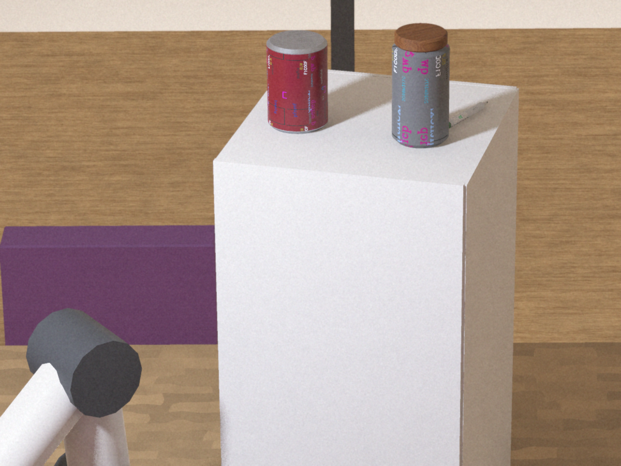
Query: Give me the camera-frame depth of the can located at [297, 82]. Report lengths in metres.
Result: 3.4
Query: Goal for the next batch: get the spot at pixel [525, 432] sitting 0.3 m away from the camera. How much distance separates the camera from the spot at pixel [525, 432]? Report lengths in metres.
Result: 3.9
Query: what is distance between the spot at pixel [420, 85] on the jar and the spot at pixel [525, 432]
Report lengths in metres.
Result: 0.7
